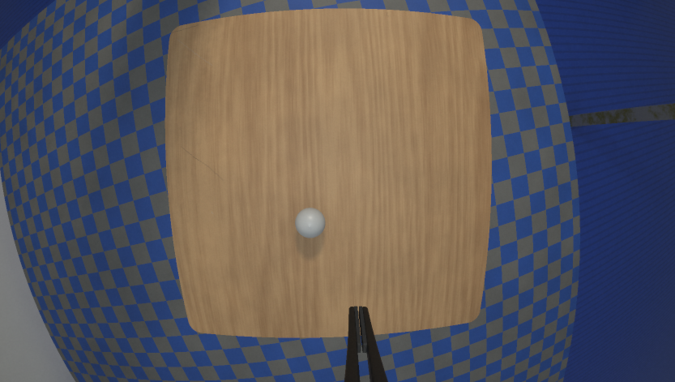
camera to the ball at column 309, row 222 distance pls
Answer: 235 mm
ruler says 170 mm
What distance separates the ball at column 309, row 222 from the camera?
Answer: 170 mm
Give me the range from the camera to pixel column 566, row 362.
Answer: 215 mm
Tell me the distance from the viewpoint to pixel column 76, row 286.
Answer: 188 mm
